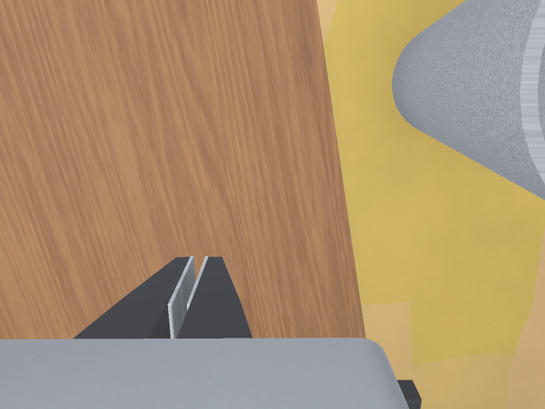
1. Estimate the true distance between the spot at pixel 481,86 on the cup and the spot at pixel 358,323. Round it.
Estimated: 15 cm.
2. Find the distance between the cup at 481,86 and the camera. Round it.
About 8 cm from the camera.
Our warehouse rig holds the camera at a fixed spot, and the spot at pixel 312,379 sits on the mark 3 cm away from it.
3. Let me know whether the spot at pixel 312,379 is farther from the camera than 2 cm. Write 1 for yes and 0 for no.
1
